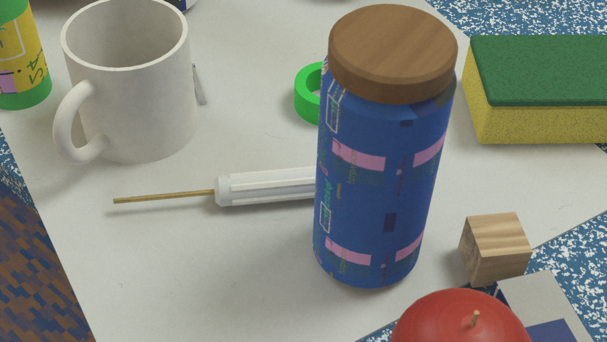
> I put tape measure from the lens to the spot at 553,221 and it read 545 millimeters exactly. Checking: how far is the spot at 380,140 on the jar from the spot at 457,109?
250 millimeters
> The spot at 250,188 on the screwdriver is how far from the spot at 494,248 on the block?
171 millimeters
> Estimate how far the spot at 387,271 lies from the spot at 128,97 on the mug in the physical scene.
216 millimeters
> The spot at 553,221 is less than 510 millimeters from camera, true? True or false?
False
